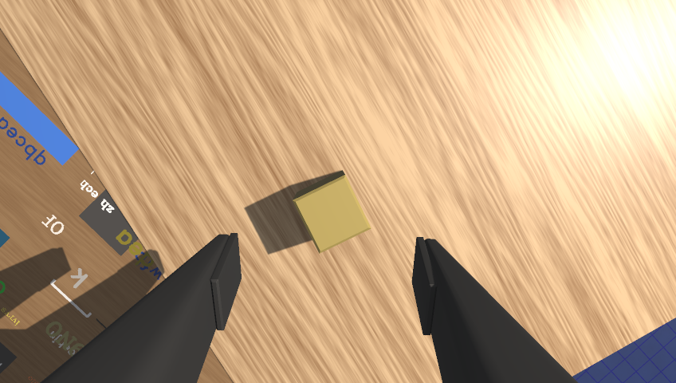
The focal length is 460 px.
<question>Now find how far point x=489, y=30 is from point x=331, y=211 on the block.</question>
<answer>142mm</answer>
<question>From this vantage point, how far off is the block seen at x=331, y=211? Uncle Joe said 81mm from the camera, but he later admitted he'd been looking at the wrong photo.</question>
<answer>236mm</answer>
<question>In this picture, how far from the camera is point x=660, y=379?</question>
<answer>1073mm</answer>
